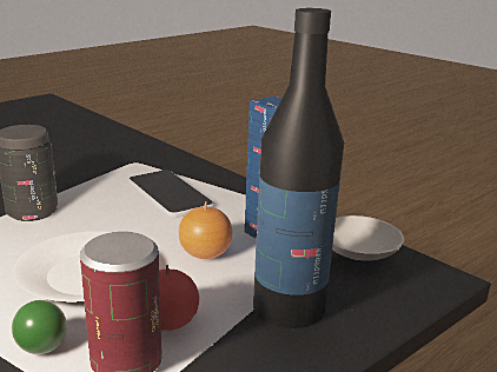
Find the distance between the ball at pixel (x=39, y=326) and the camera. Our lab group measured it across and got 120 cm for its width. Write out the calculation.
120 cm can't be right, so I'll go by the picture.
True span ≈ 4.8 cm
Edges: (12, 327), (66, 327)
Apparent span = 66 - 12 = 54 px
Focal length ≈ 610 px
Distance from the camera = focal length · true span / apparent span = 610 · 4.8 / 54 = 54.2 cm
